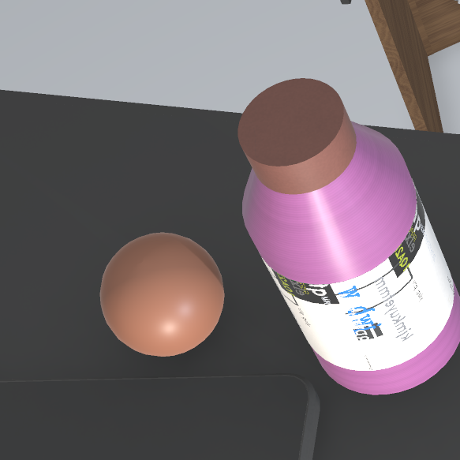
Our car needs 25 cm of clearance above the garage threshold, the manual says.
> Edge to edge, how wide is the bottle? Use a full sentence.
The width across the bottle works out to 5 cm.
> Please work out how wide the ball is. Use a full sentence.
Edge to edge, the ball spans 4 cm.
